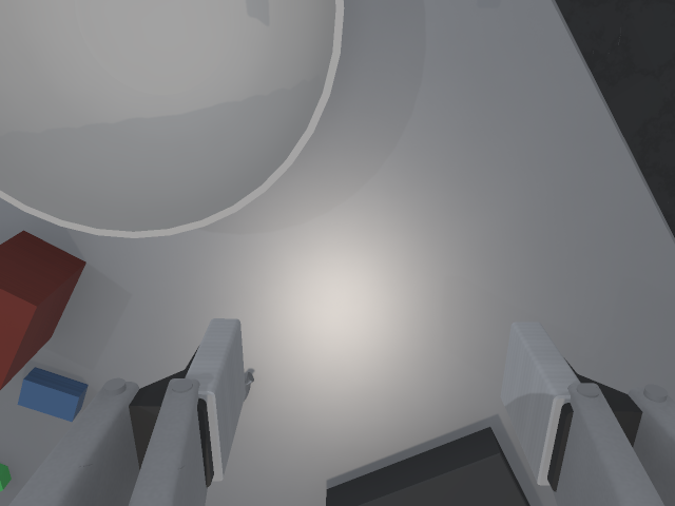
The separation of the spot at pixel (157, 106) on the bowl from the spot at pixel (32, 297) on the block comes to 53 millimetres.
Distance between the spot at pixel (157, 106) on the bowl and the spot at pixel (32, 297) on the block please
53 millimetres

